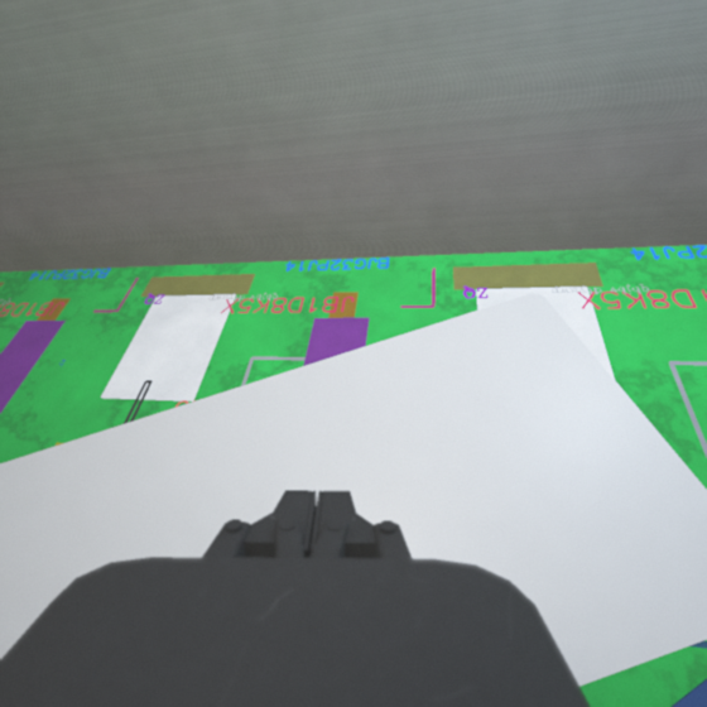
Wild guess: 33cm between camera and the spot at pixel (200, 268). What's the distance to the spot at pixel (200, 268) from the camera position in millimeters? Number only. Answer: 463
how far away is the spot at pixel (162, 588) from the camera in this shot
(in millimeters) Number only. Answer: 69
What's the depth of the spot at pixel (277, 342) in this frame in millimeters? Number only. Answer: 377
